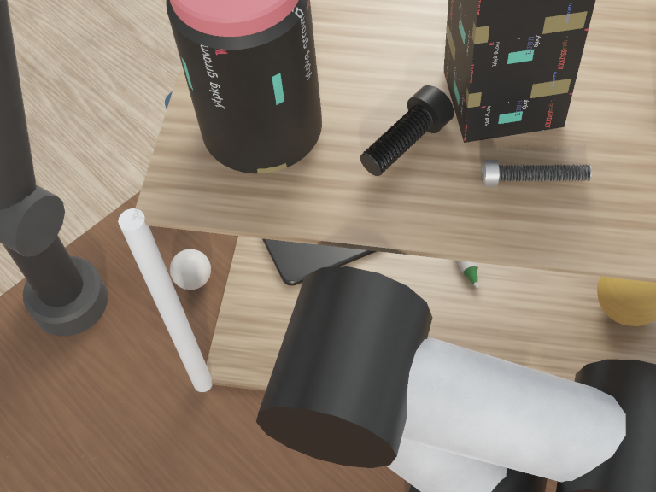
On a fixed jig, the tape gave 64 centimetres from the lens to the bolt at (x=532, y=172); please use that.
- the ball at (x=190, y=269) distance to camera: 92 centimetres
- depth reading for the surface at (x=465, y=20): 60.2 centimetres
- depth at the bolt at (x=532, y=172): 64 centimetres
